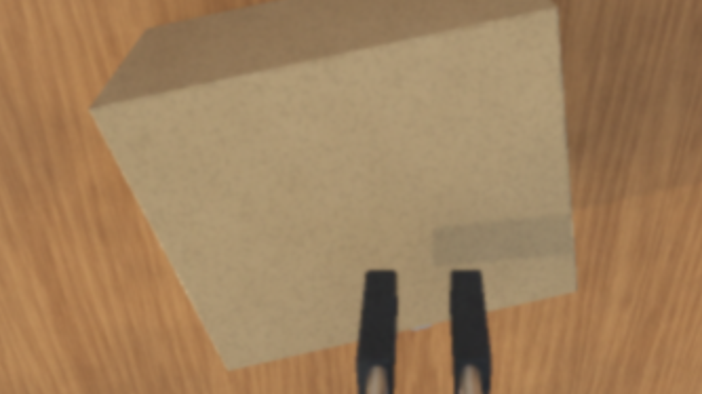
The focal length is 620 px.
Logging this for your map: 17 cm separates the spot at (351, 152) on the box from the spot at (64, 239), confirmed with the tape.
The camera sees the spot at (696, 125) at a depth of 28 cm.
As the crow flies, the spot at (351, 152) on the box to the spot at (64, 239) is 17 cm.
